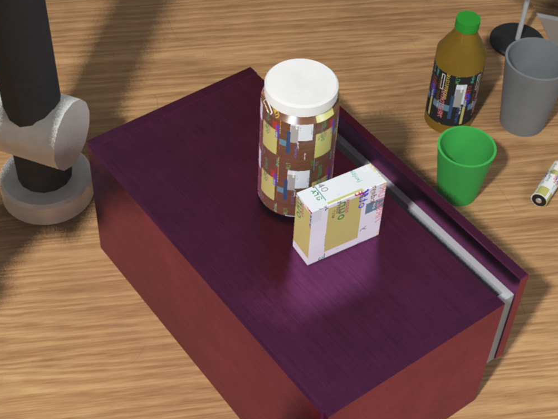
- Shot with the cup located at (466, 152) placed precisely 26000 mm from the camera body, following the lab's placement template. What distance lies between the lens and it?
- Roughly 1343 mm. The 26000 mm figure must have the wrong number or unit.
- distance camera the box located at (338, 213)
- 1020 mm
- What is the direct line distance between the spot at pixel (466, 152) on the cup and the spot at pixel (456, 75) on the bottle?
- 97 mm
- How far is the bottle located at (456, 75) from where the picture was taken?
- 1353 mm
